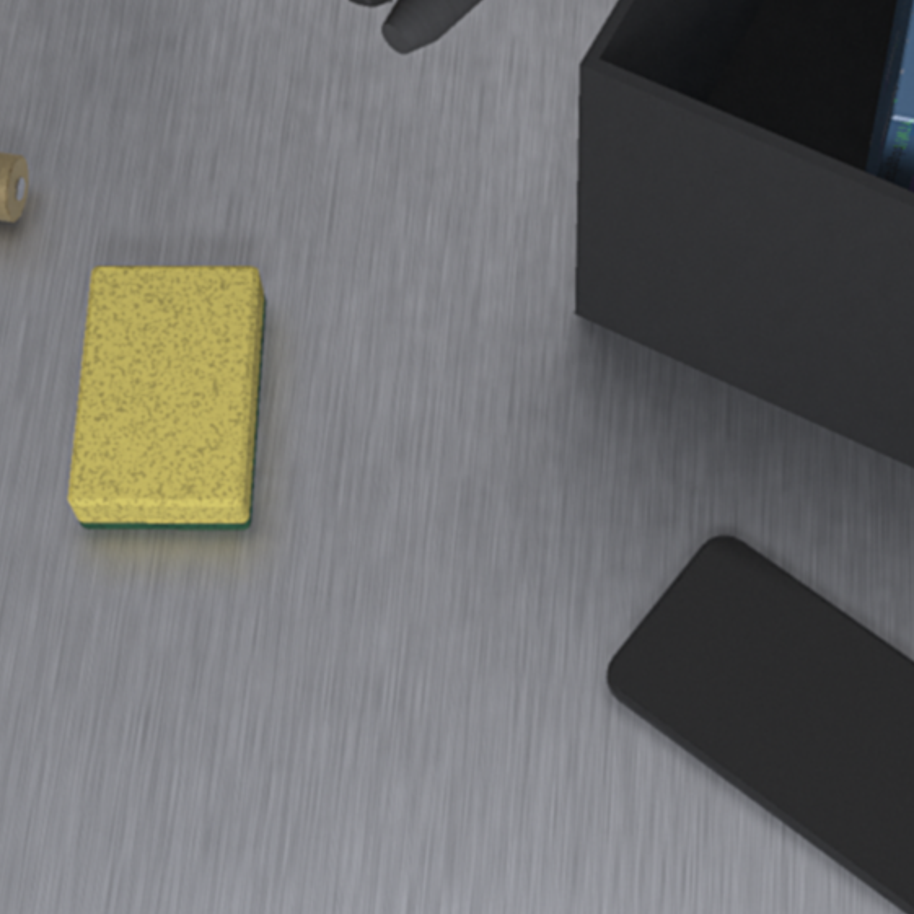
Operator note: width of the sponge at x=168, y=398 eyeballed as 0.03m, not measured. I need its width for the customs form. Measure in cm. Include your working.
Distance from the camera ≈ 80.9 cm
Opposite edges: (78, 391), (257, 403)
Size in the image = √((257 − 78)² + (403 − 391)²) = 179 px
Focal length ≈ 2240 px
Real size = distance from the camera × size in the image ÷ focal length = 80.9 × 179 ÷ 2240 = 6.5 cm
